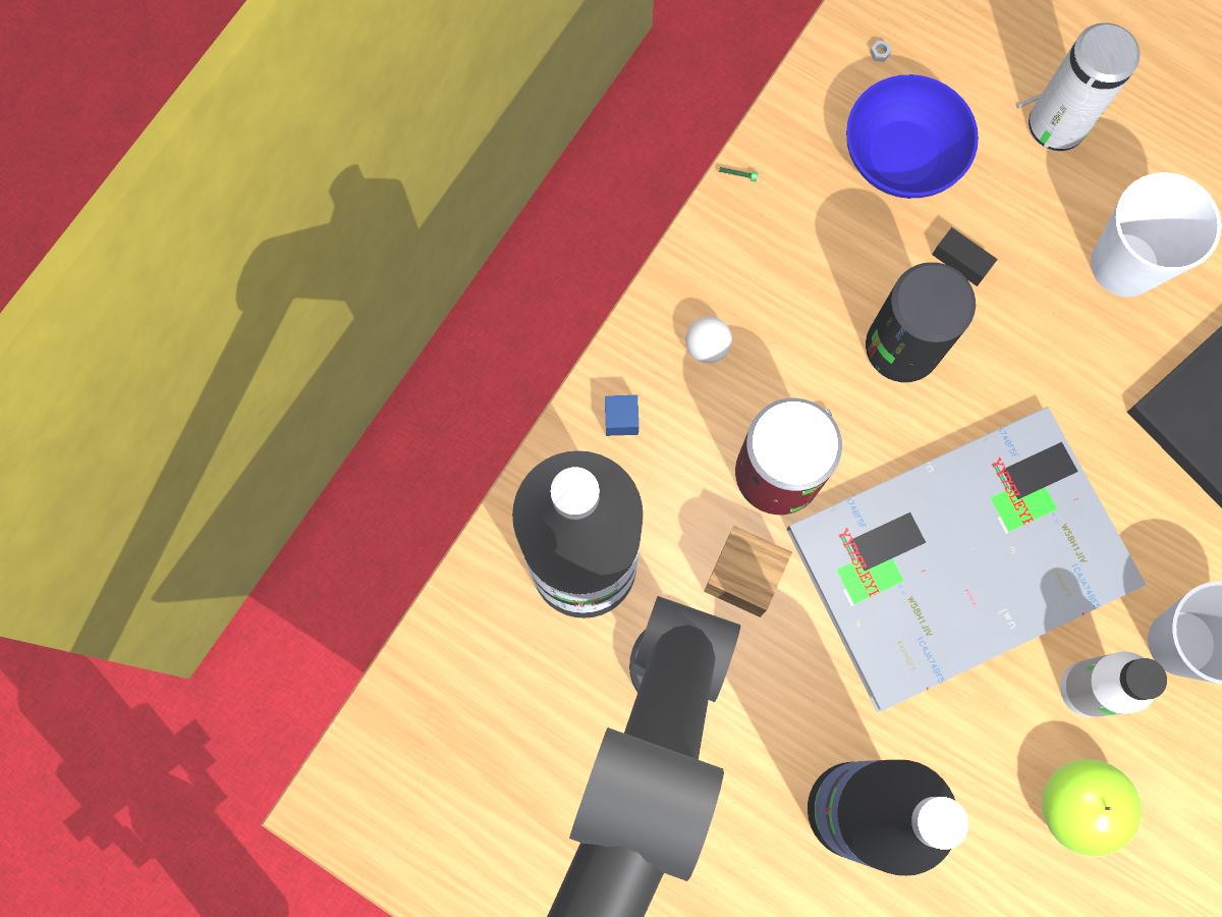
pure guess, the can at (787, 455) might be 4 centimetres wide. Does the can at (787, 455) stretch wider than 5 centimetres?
Yes
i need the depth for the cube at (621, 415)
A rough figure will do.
About 115 centimetres
